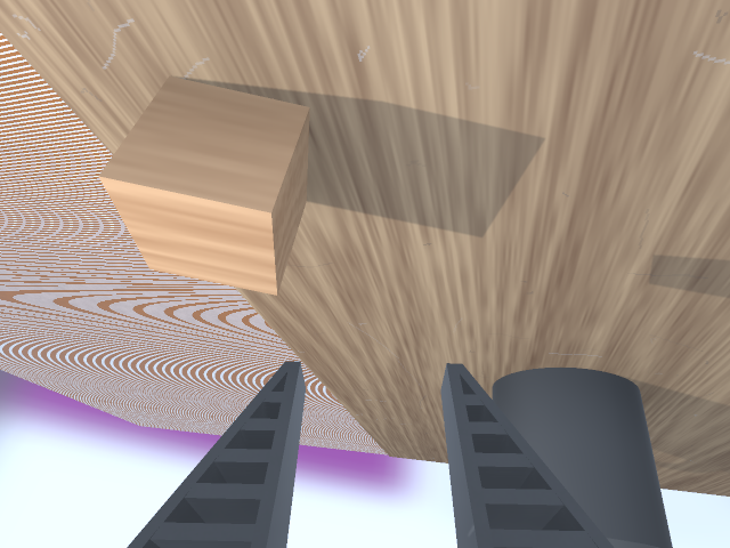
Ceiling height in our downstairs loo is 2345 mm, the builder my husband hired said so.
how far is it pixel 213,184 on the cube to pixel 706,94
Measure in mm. 111 mm
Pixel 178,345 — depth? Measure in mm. 2594 mm
